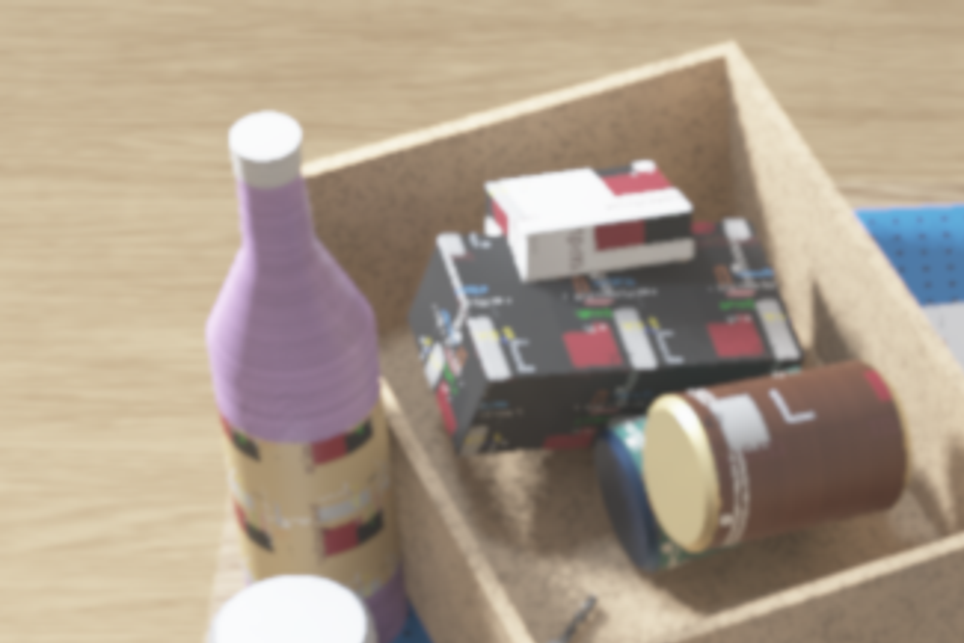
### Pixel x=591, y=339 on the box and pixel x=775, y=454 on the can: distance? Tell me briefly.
0.15 metres

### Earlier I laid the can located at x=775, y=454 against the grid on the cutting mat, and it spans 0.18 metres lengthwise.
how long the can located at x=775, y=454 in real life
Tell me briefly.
0.18 metres.

